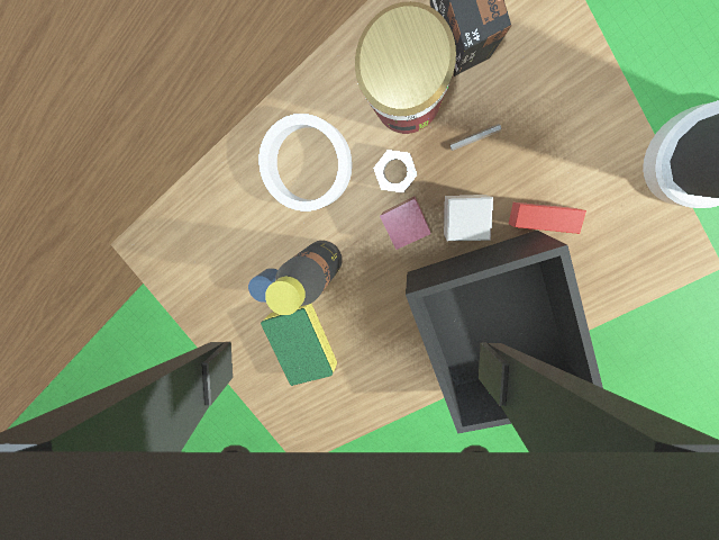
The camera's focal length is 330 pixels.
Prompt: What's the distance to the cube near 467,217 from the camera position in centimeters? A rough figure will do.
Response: 31

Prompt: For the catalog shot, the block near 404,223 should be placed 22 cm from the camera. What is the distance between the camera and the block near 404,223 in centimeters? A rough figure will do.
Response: 33

